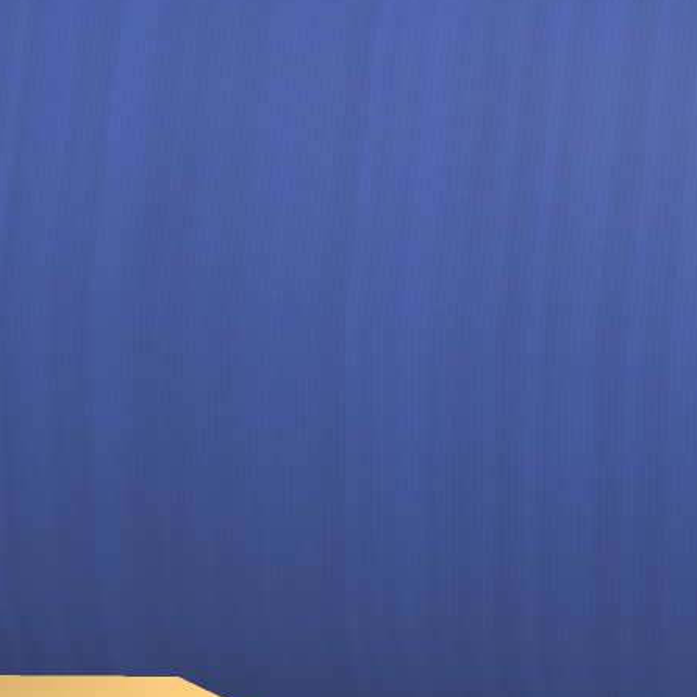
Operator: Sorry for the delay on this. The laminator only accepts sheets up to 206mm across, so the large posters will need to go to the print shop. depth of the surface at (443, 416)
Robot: 255mm
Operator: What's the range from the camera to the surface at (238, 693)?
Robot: 270mm
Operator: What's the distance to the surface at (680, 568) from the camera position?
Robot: 253mm
